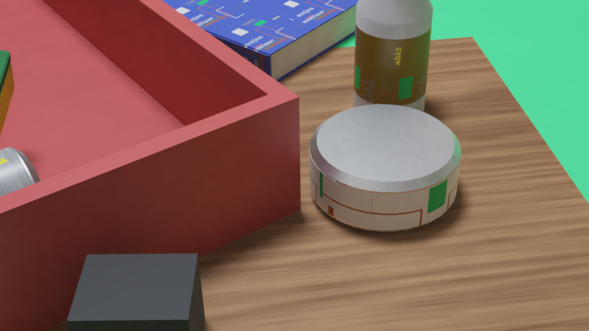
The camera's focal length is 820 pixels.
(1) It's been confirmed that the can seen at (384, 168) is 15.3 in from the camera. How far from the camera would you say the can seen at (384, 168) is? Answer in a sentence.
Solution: The can seen at (384, 168) has a depth from the camera of 15.3 in.
